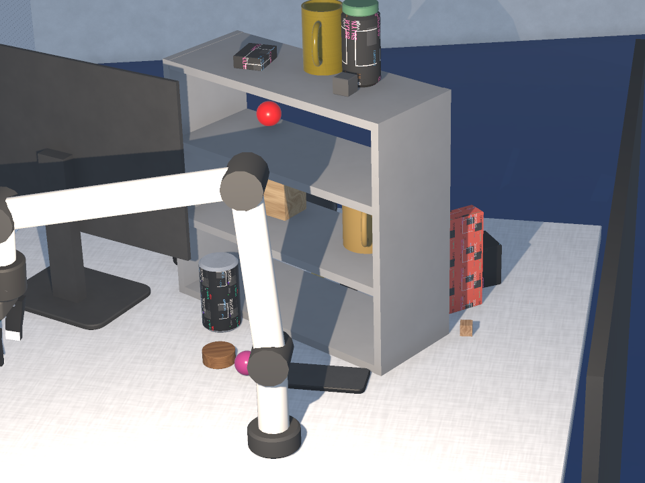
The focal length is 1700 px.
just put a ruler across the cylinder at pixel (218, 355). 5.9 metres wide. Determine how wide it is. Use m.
I think there's been a mix-up: it looks like 0.05 metres, not 5.9 metres.
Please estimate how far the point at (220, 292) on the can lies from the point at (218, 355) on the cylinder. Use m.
0.12 metres
